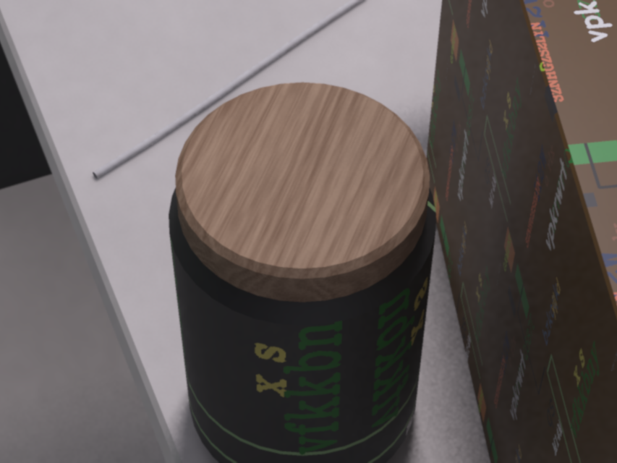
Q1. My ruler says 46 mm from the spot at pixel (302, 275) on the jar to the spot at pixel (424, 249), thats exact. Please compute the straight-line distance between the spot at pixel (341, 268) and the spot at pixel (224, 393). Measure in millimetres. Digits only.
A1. 79

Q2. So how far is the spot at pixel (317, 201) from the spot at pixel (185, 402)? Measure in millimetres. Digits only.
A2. 139

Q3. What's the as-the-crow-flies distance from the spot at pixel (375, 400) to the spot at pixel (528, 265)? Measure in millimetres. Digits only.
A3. 74

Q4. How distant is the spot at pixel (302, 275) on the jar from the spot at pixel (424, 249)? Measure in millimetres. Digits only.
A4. 46

